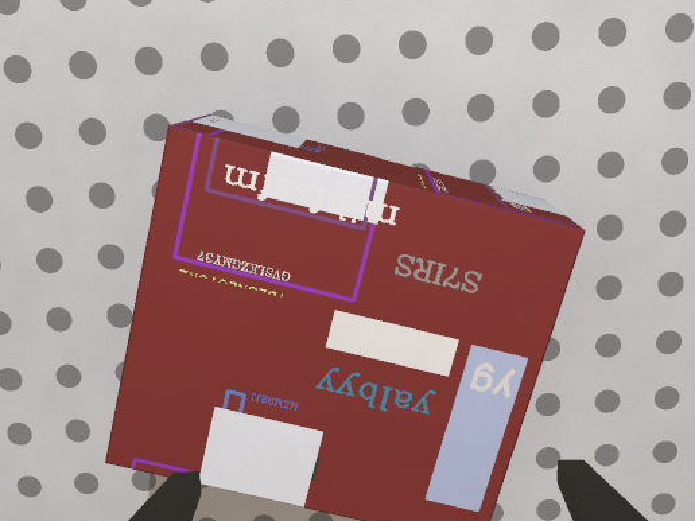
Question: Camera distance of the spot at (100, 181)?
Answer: About 9.7 inches.

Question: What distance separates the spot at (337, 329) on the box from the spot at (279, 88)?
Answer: About 3.2 inches.

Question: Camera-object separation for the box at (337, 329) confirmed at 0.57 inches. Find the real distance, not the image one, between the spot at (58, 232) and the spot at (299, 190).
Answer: About 4 inches.

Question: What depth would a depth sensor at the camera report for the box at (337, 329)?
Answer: About 8.1 inches, going by the photo. Is 0.57 inches a typo?

